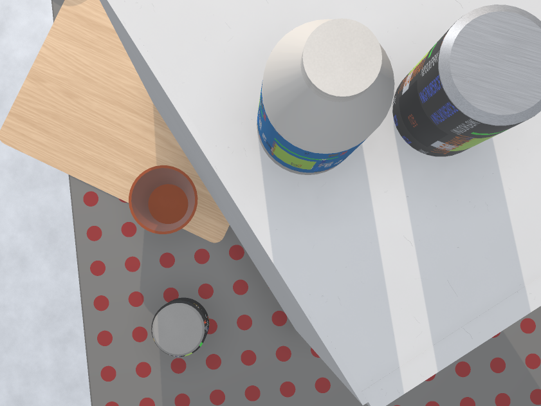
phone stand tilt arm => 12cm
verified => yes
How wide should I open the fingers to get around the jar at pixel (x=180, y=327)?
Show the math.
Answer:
Depth ≈ 105.5 cm
Edges: (159, 348), (201, 305)
Size in pixels = √((201 − 159)² + (348 − 305)²) = 60 px
Focal length ≈ 990 px
Actual size = depth × size in pixels ÷ focal length = 105.5 × 60 ÷ 990 = 6.4 cm
